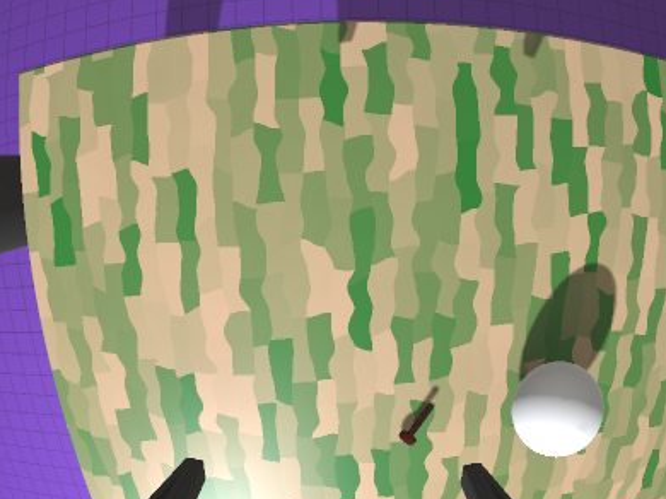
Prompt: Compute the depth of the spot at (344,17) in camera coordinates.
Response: 83.3 cm.

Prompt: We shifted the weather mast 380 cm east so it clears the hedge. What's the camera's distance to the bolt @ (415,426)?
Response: 21.4 cm.

